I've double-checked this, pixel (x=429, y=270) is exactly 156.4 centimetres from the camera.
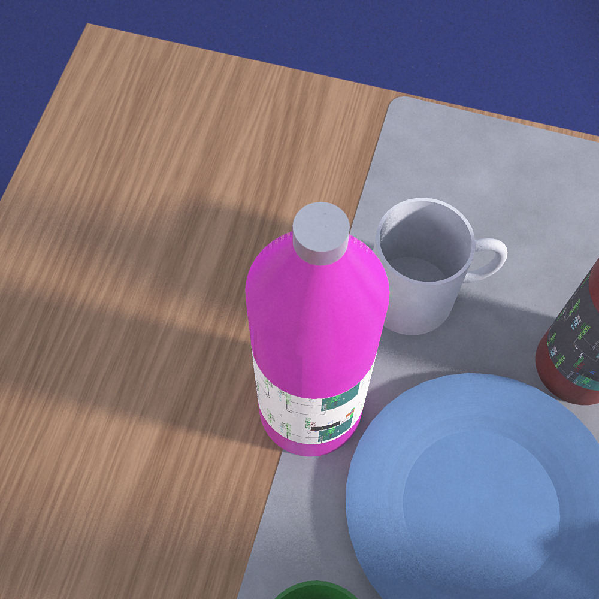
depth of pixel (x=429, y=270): 156.4 centimetres
